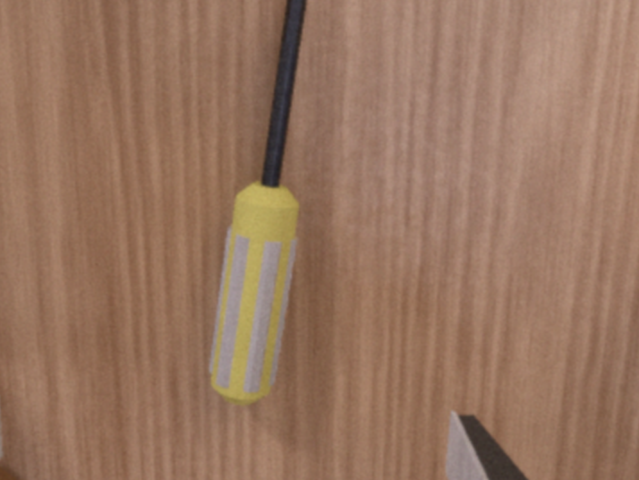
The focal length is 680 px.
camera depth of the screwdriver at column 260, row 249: 135 millimeters
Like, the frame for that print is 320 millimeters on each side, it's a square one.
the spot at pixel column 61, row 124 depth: 141 millimeters
